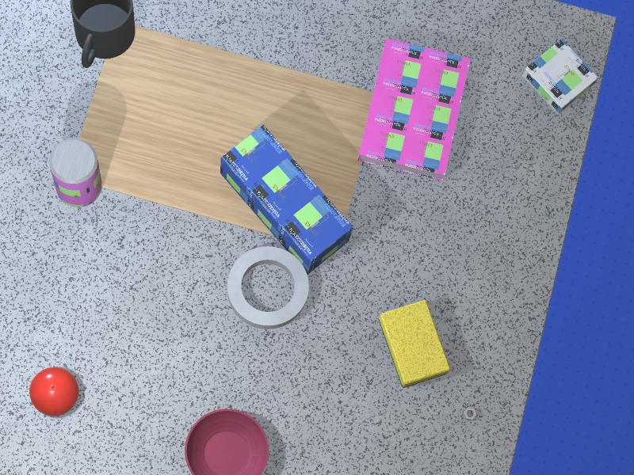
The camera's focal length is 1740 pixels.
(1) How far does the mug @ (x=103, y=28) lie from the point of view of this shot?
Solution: 2.56m or so.
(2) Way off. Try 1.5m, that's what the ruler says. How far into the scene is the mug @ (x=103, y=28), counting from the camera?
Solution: That's 1.5m.
